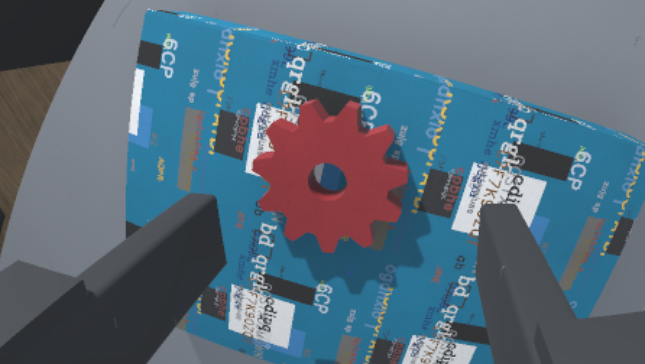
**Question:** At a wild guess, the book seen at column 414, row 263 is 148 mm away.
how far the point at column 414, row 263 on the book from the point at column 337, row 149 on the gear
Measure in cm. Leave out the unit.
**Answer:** 5

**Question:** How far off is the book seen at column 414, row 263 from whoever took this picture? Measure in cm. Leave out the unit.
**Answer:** 14.5

